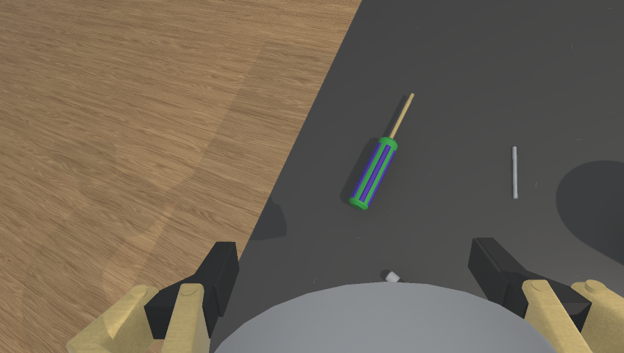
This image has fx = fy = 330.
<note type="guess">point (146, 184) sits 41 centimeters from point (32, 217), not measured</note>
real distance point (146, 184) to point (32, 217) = 65.6 centimeters
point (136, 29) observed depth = 200.6 centimeters
